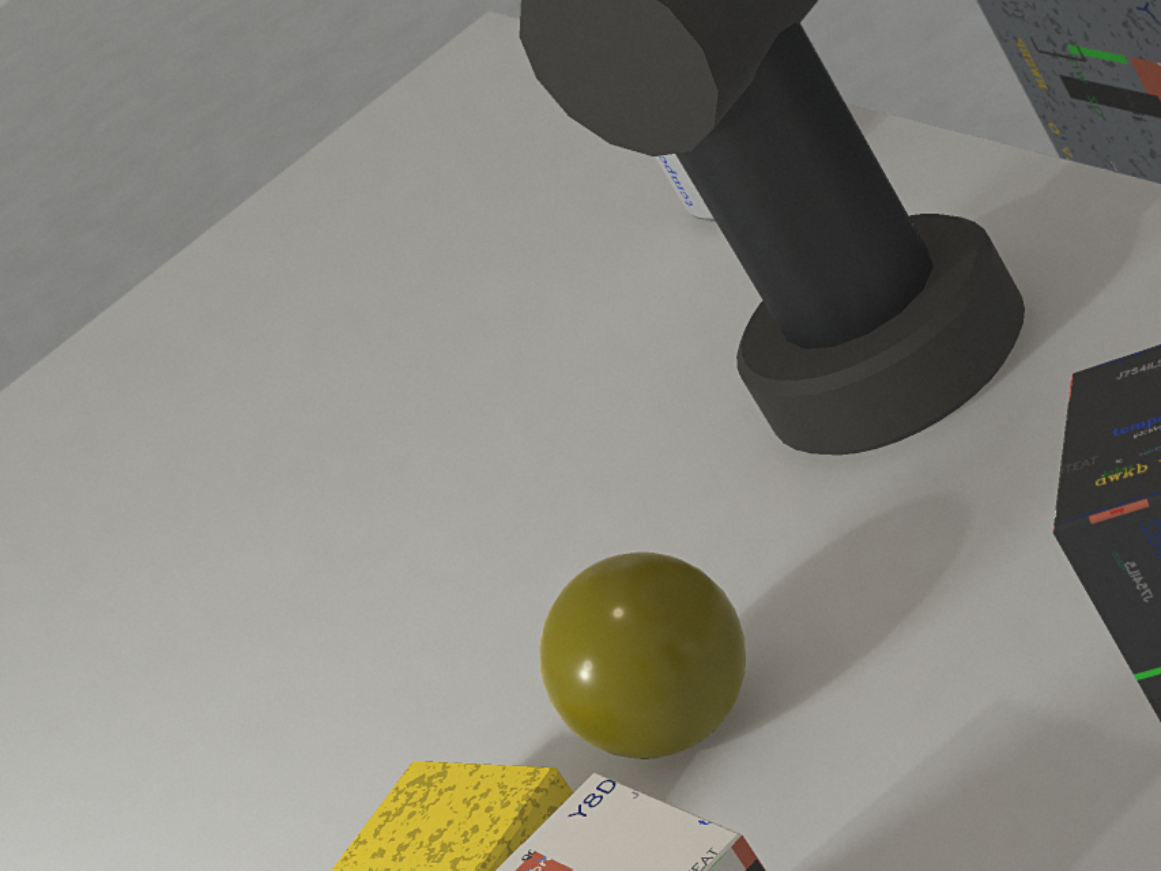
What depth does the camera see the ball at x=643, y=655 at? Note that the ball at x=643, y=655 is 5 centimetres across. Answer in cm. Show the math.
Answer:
Physical size = 5.0 cm (your figure)
Edges: (569, 582), (715, 728)
Apparent size = √((715 - 569)² + (728 - 582)²) = 206 px
Focal length ≈ 3100 px
Depth = focal length · physical size / apparent size = 3100 · 5.0 / 206 = 75.2 cm
